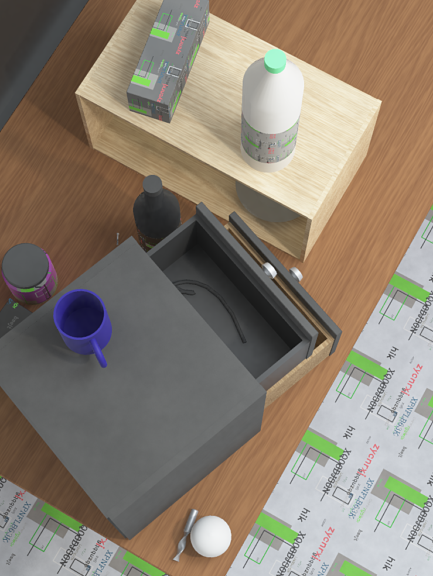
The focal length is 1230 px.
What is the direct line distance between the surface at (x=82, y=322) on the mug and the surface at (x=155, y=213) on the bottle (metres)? 0.26 m
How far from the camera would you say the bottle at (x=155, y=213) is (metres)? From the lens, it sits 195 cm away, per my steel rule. 1.95 m
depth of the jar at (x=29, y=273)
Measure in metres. 2.05 m
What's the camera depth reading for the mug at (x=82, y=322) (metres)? 1.78 m
